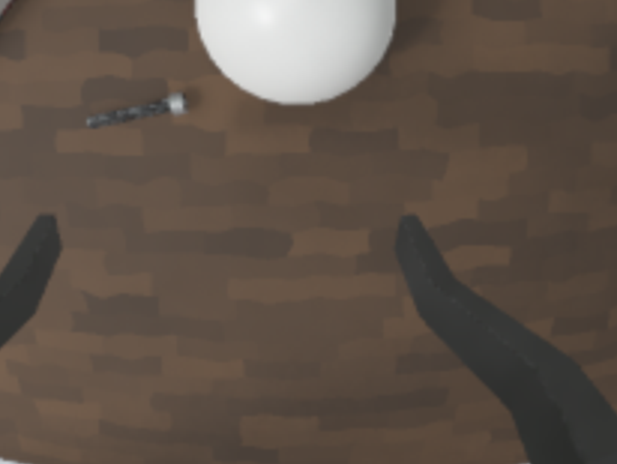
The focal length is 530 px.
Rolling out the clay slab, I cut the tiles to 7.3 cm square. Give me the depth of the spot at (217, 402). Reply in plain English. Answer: It's 21 cm away.
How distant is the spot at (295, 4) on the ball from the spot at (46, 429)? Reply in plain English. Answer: Somewhere around 21.1 cm.
